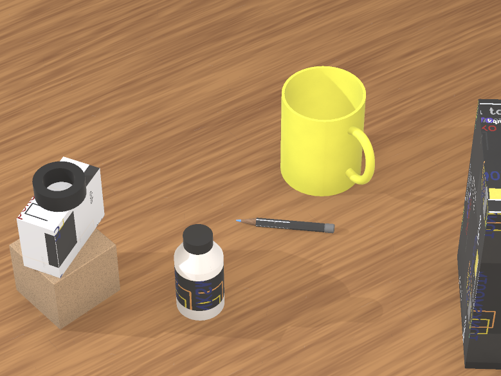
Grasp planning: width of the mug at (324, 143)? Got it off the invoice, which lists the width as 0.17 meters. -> 0.17 meters
